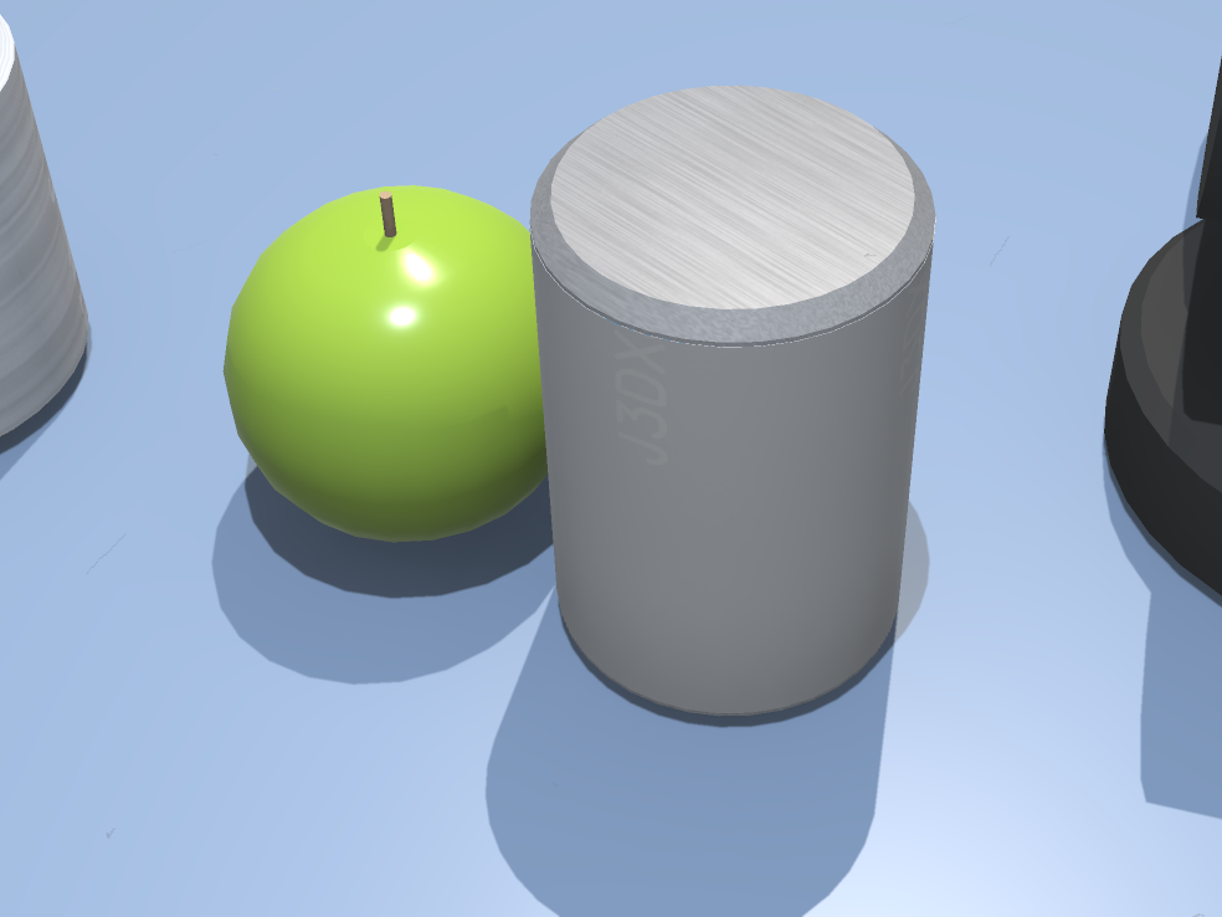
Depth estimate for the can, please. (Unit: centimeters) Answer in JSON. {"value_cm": 35.4}
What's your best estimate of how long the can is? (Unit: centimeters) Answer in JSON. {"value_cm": 12.6}
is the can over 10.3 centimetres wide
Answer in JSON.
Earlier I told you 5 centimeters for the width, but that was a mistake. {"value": false}
